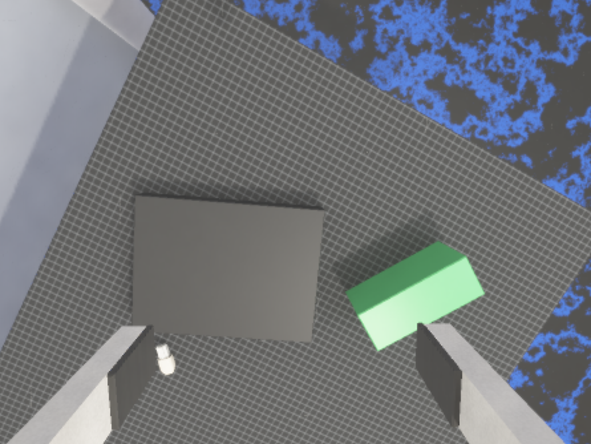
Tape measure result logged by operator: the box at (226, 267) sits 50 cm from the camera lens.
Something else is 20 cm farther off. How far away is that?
70 cm
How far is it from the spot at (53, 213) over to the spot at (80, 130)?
approx. 31.8 cm
